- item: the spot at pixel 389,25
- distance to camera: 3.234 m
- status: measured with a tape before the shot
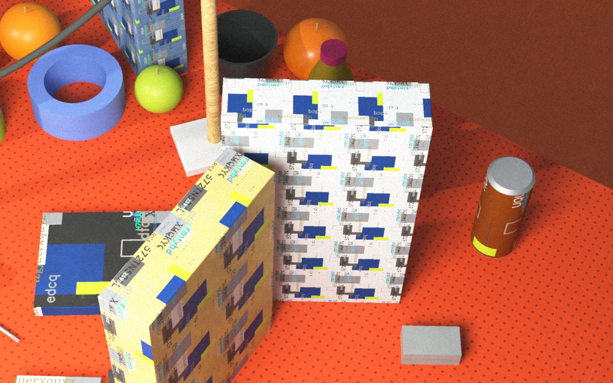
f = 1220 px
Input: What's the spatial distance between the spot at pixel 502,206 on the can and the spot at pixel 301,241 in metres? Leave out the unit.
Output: 0.263
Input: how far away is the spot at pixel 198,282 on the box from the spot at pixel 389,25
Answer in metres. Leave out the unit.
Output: 2.095
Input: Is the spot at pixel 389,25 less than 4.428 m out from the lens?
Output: Yes
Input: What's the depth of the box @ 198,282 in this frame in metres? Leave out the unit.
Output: 1.236
